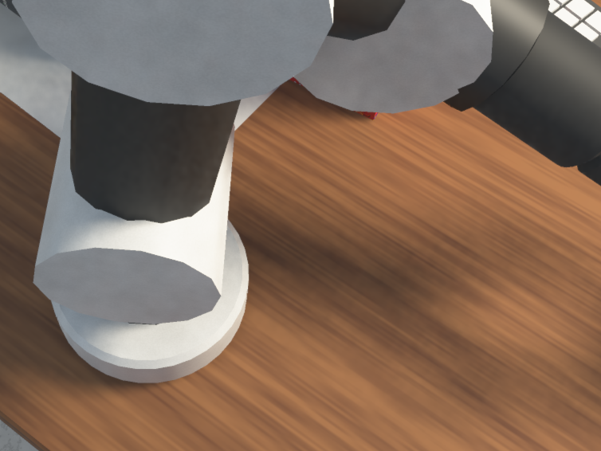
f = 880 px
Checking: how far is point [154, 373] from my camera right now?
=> 52.3 cm
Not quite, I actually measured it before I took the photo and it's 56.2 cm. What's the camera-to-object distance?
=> 56.2 cm
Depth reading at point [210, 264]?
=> 45.6 cm
